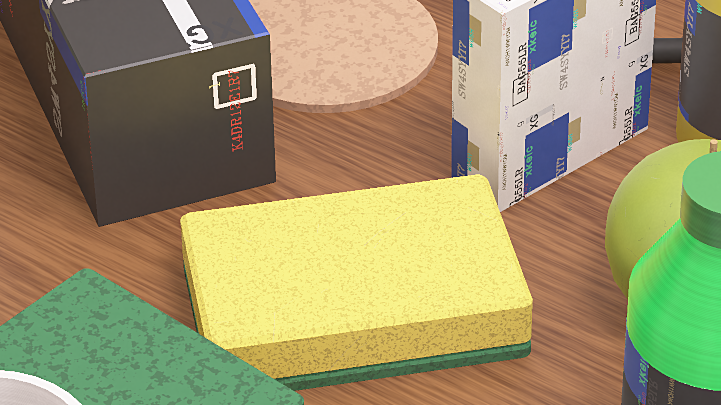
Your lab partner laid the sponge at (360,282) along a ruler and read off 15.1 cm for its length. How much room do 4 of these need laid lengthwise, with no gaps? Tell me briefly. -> That comes to 60.4 cm.
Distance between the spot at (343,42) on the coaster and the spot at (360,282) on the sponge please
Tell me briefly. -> I get 23.2 cm.
